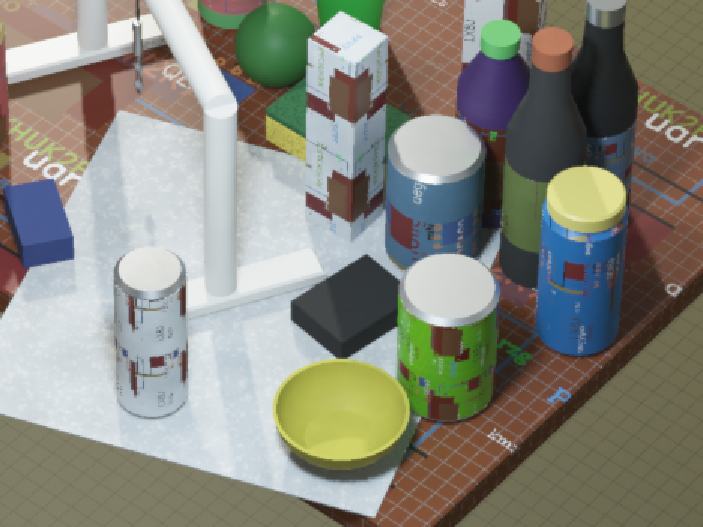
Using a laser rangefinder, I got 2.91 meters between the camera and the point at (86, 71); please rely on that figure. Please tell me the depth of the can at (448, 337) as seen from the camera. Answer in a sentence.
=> Relative to the camera, the can at (448, 337) sits at a depth of 2.64 meters.
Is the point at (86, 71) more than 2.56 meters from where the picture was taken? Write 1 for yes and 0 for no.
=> 1
